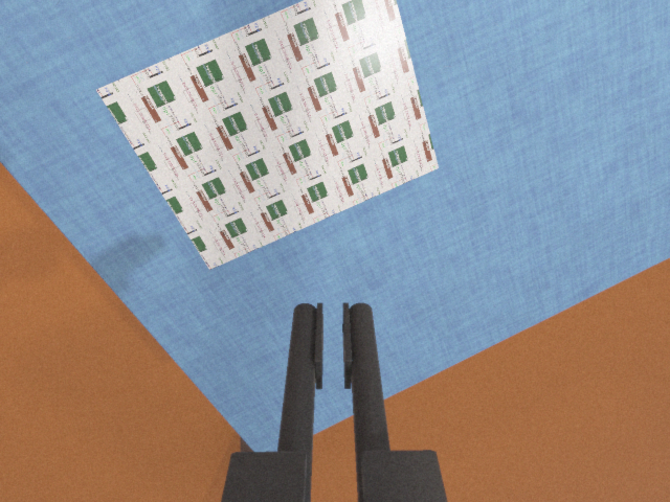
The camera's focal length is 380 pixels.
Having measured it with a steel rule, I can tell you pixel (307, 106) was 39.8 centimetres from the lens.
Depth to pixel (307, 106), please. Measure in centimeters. 39.8
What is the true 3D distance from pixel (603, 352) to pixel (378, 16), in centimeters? 223.4
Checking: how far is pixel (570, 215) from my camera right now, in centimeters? 52.5
